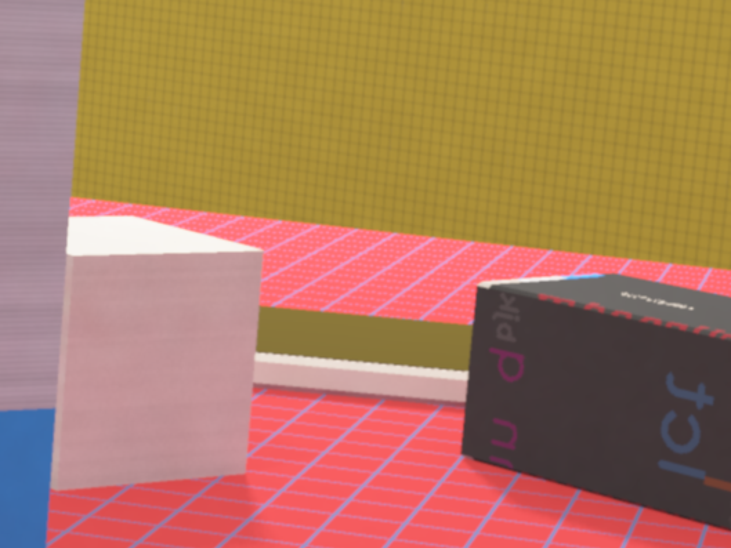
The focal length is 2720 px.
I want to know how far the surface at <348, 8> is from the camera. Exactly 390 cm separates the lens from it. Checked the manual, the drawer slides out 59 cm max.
390 cm
